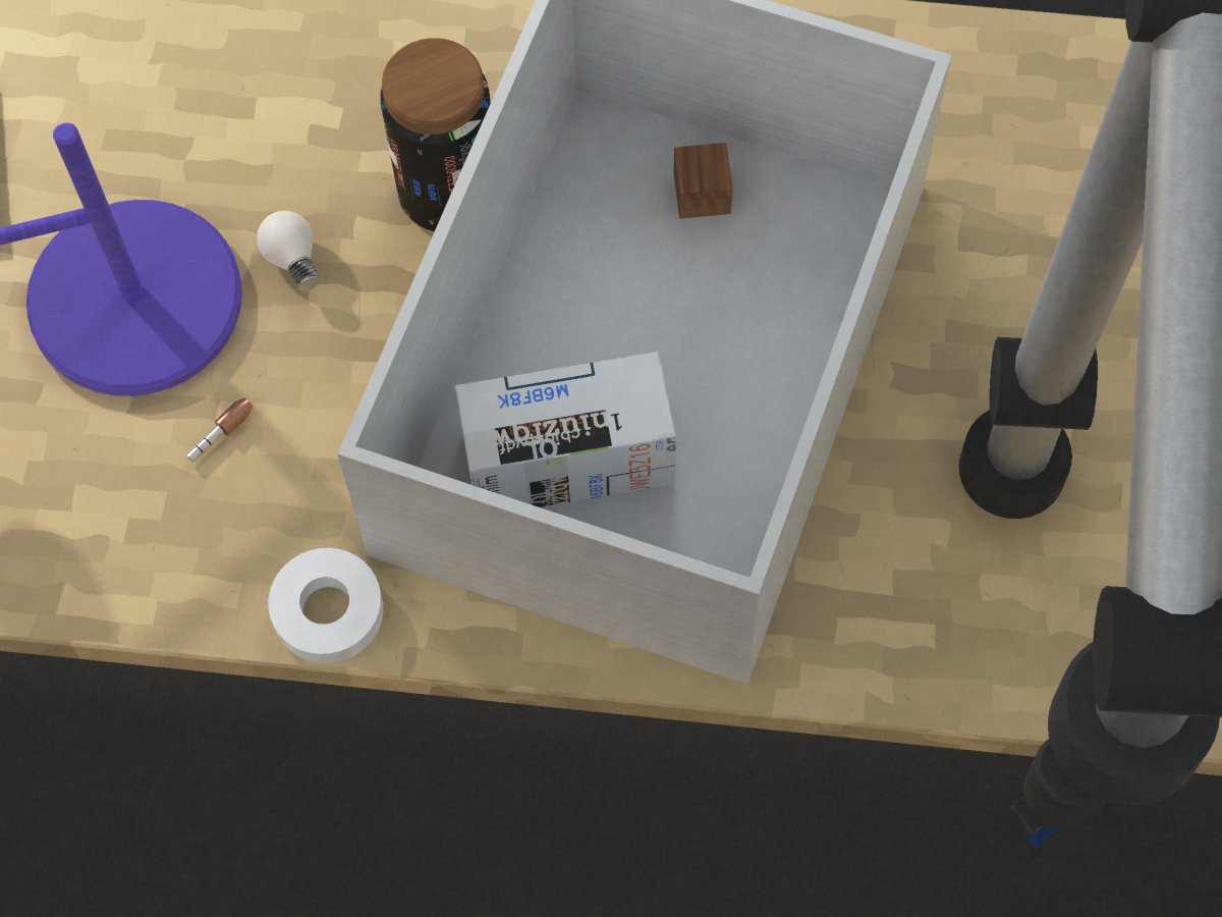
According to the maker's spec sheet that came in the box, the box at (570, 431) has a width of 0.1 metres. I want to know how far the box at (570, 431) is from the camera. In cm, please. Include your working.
Real span ~ 10.0 cm (as stated)
Edge pixels: (466, 451), (671, 416)
Span in pixels = sqrt((671 - 466)**2 + (451 - 416)**2) = 208 px
Focal length ~ 2480 px
Depth = focal length * real span / span in pixels = 2480 * 10.0 / 208 = 119.2 cm
